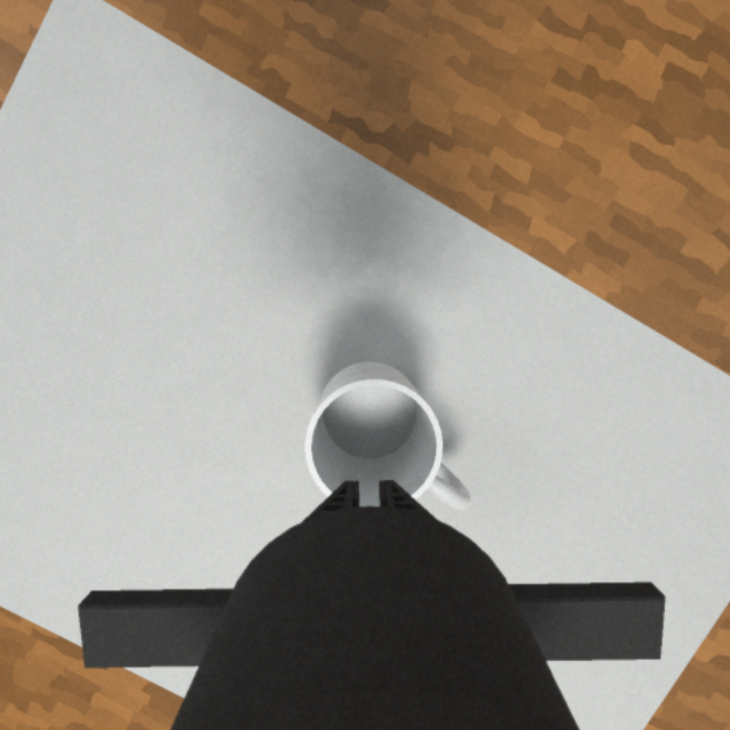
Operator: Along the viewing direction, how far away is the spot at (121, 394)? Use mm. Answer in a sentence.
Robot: In camera coordinates, the spot at (121, 394) has a depth of 329 millimetres.
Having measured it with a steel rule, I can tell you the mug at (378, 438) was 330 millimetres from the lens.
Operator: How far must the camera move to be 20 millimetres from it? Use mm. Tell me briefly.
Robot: That would be 310 millimetres.
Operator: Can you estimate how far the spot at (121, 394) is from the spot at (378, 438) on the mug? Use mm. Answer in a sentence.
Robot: Between the spot at (378, 438) on the mug and the spot at (121, 394), the distance is 175 millimetres.
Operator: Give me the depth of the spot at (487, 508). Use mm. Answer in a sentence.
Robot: The camera sees the spot at (487, 508) at a depth of 341 millimetres.
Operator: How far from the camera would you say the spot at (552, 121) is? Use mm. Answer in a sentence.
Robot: The z-distance from the camera to the spot at (552, 121) is 315 millimetres.
